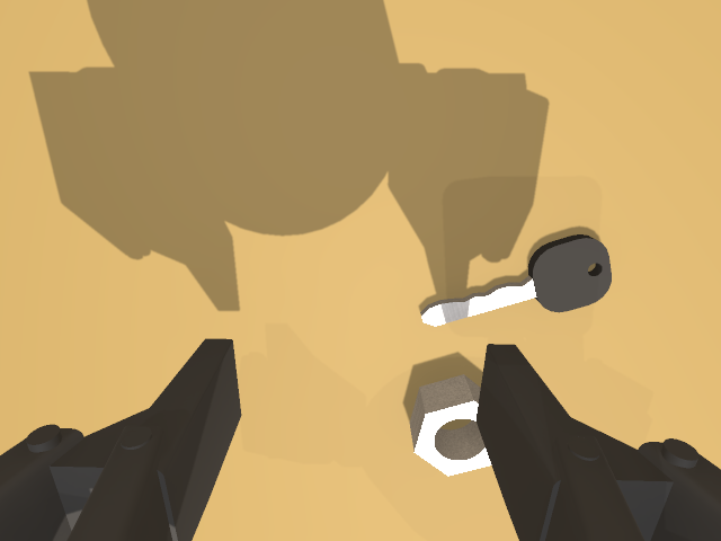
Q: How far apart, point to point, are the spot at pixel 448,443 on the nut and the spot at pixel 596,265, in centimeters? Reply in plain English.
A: Roughly 7.2 cm.
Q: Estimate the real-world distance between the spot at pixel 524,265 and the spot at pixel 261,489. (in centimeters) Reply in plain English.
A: Roughly 12.2 cm in a straight line.
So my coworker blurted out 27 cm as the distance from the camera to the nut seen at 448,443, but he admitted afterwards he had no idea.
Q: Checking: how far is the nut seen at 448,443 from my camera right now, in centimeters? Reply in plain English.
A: The camera is 14 cm from the nut seen at 448,443.
